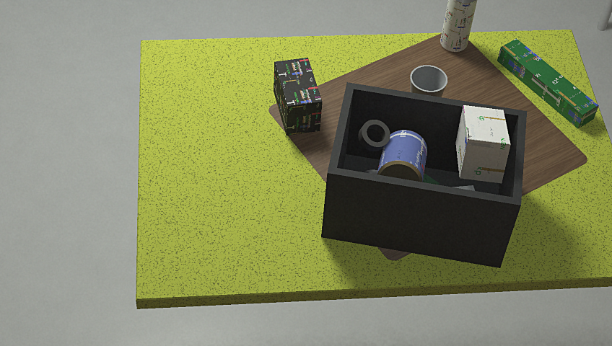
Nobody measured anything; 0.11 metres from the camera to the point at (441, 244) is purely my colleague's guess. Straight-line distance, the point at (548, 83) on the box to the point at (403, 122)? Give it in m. 0.34
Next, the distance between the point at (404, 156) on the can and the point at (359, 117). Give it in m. 0.15
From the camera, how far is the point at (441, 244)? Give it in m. 1.73
